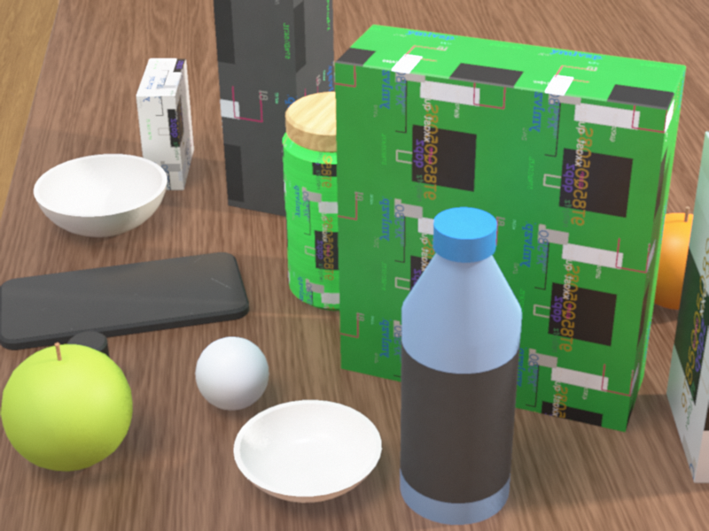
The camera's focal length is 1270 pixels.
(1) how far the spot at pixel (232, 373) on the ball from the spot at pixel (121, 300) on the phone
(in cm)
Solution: 14.6 cm
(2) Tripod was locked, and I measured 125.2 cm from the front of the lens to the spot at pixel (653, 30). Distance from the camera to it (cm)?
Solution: 125.2 cm
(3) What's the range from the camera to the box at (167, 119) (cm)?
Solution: 94.8 cm
